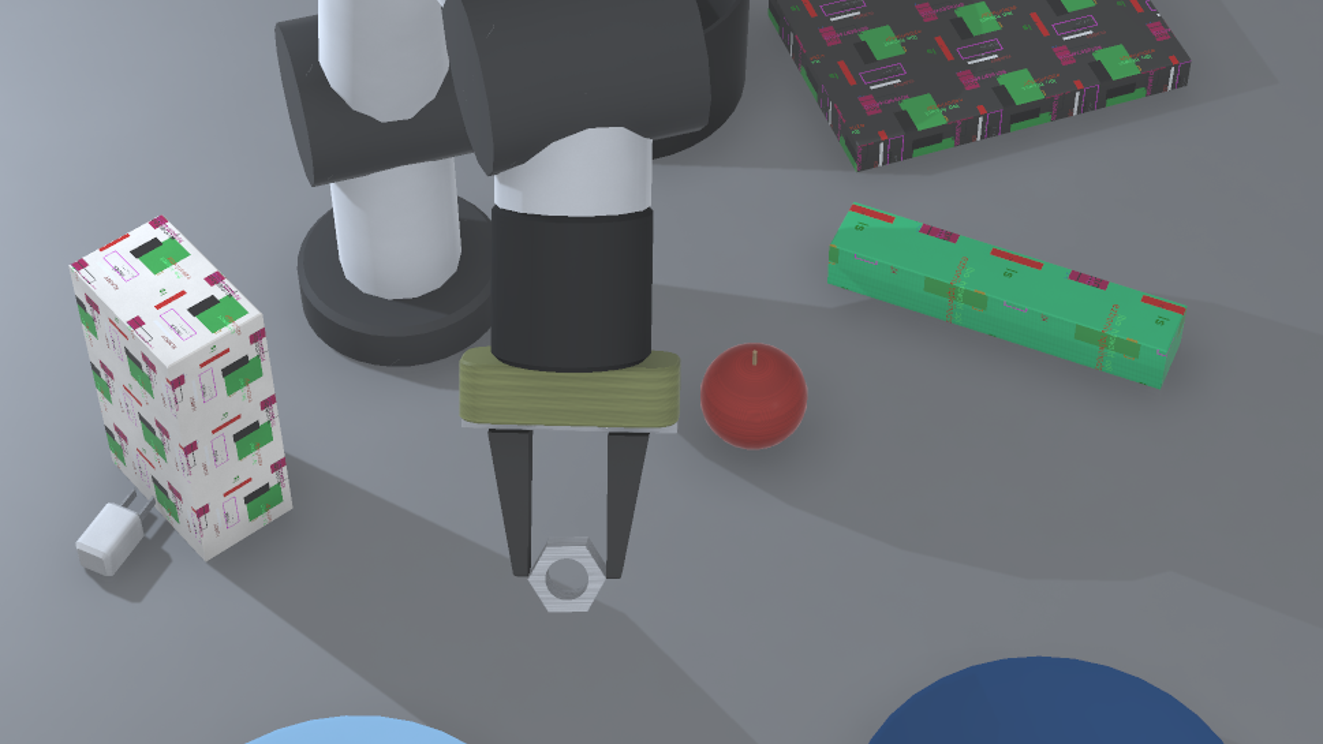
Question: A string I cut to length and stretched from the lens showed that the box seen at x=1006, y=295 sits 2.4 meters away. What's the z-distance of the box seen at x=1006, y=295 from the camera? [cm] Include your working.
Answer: Distance ≈ 240.0 cm (from the question)
Answer: 240.0 cm
